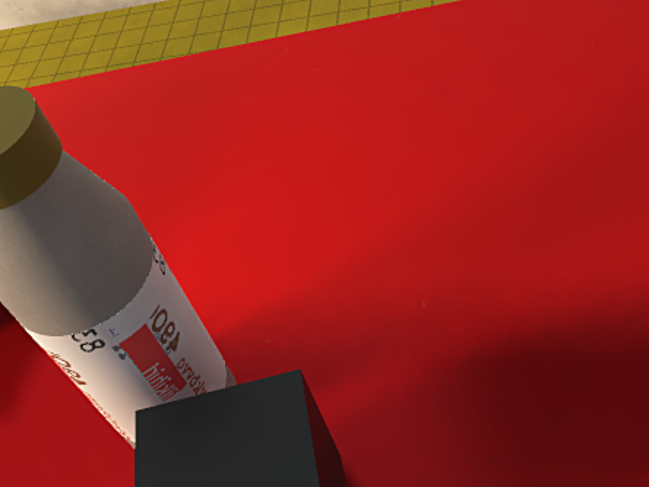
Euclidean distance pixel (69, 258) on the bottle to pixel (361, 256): 13.8 cm
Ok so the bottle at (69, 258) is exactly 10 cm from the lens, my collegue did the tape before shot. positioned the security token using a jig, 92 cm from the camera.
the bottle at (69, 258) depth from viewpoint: 10 cm
